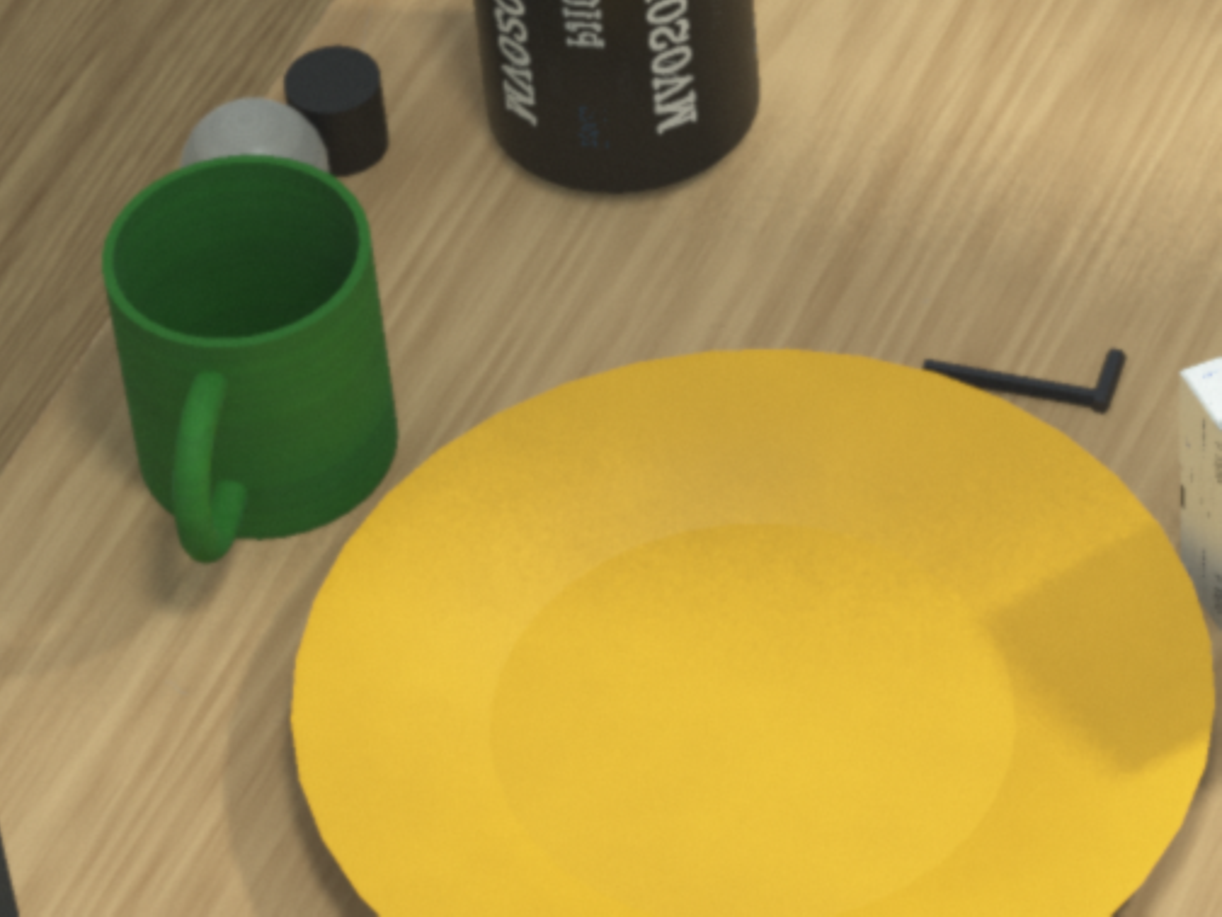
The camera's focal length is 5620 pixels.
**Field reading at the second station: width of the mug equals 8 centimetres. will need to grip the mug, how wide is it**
It's 8 centimetres, as stated.

